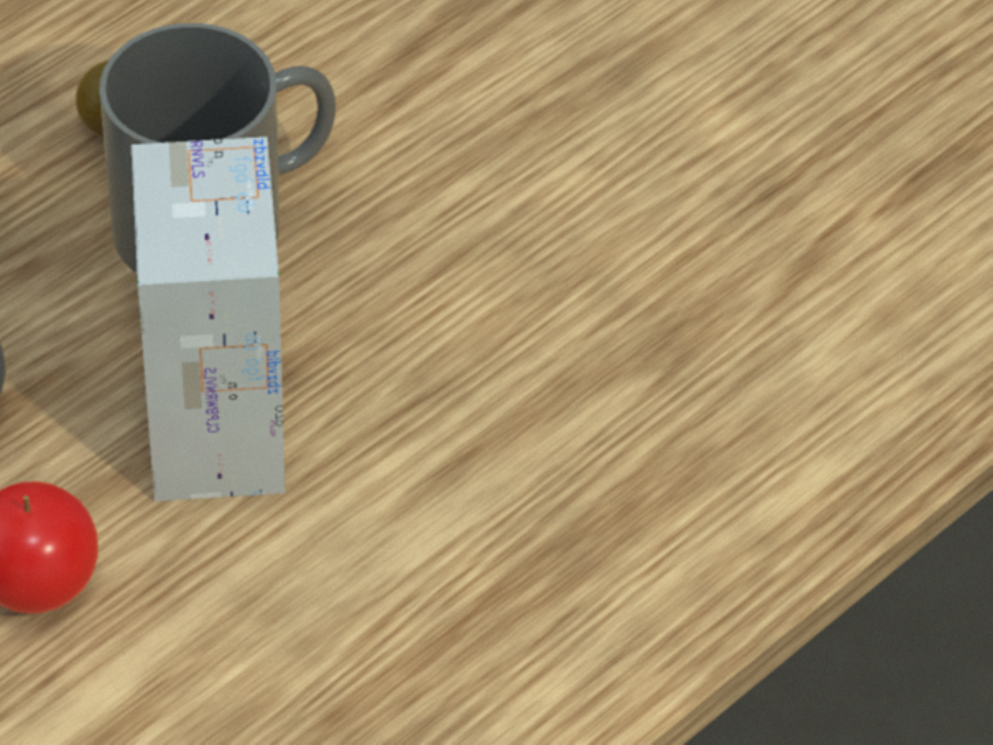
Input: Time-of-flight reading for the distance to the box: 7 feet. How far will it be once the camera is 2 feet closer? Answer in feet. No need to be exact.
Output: 5 feet
